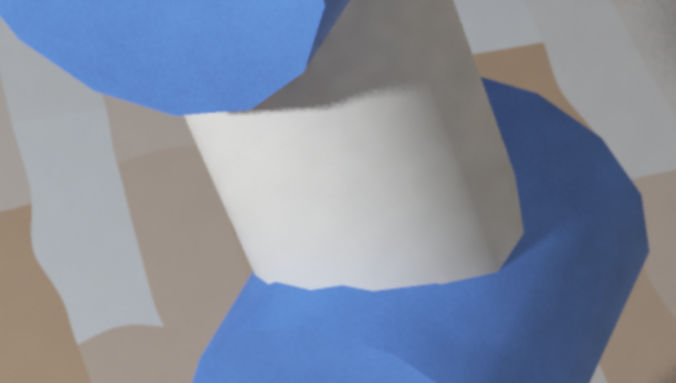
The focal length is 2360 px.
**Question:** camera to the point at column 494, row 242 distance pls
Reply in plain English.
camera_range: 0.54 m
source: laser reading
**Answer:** The camera is 0.54 m from the point at column 494, row 242.

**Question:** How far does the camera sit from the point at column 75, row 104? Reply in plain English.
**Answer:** The camera is 0.889 m from the point at column 75, row 104.

